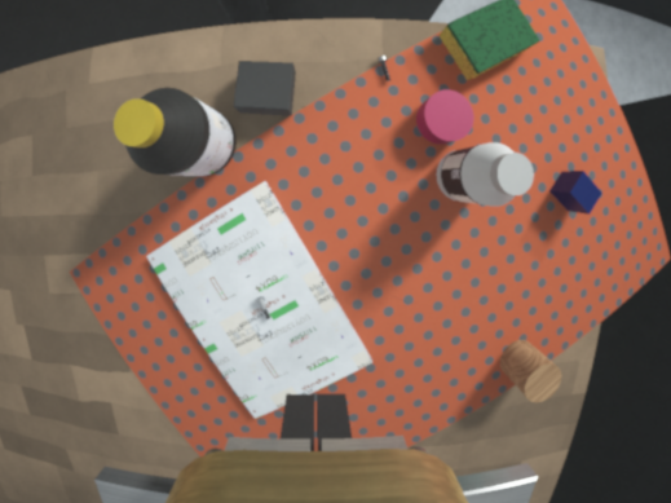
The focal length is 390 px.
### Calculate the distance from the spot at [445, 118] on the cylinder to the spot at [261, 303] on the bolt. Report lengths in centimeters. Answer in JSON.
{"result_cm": 24.1}

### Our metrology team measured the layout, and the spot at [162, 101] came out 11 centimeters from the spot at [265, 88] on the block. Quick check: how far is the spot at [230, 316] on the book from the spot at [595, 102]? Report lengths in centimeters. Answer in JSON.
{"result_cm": 45.4}

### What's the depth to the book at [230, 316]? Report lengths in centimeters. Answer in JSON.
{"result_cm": 37.1}

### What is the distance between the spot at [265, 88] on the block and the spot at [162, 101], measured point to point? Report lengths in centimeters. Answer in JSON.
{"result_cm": 11}

